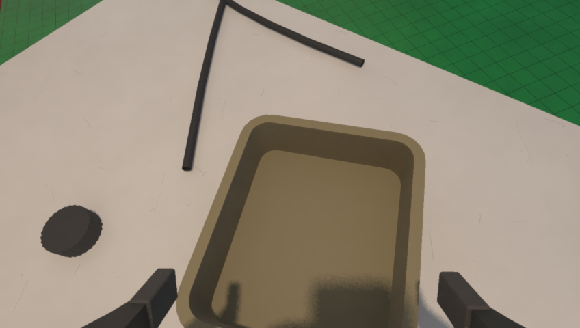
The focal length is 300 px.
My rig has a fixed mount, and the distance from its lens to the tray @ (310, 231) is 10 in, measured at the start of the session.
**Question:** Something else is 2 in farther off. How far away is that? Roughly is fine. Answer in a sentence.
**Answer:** That comes to 12 in.

